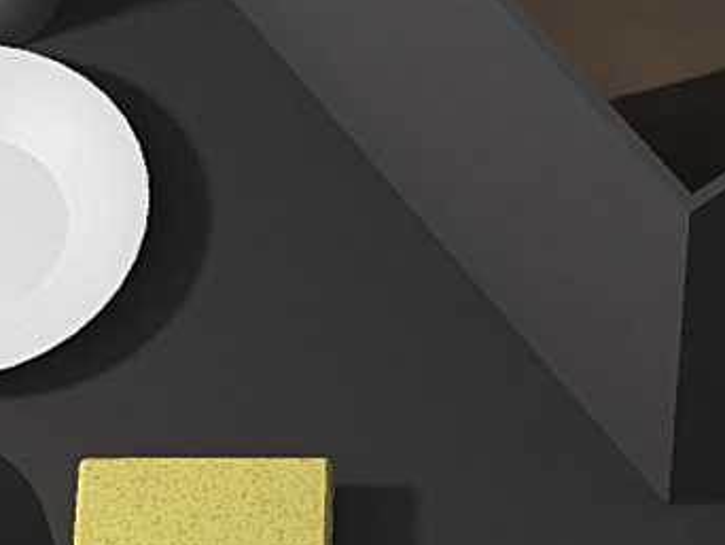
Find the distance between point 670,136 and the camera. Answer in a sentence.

That's 50.1 in.

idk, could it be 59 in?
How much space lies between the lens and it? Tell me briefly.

Close to 50.1 in.

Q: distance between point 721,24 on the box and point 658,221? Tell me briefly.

About 6.8 in apart.

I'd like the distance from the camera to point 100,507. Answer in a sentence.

That's 49 in.

